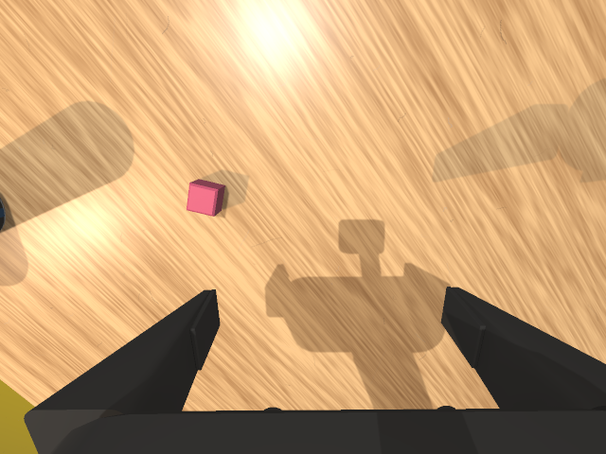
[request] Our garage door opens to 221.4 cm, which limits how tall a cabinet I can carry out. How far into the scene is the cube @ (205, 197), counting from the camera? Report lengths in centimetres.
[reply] 21.9
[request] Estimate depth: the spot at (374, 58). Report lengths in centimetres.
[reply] 20.6
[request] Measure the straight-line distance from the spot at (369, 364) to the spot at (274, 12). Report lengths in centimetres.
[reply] 29.7
